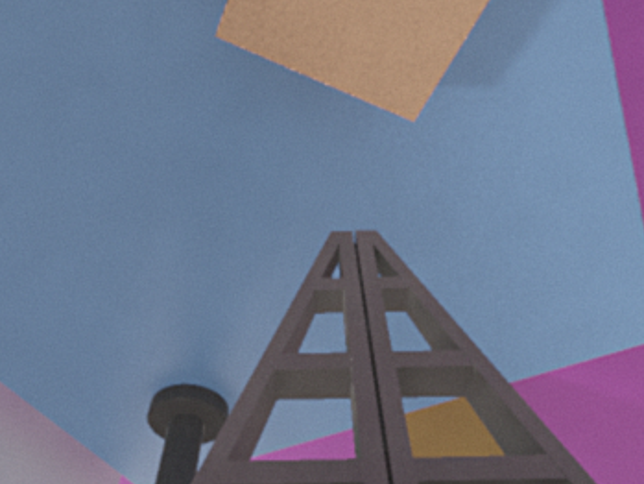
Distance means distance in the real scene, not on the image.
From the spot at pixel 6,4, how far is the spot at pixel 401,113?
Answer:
27.3 centimeters.
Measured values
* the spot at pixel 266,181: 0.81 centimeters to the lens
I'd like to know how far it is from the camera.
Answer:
Roughly 42.8 centimeters. The 0.81 centimeters figure must have the wrong number or unit.
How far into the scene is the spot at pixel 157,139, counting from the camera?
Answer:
40.1 centimeters.
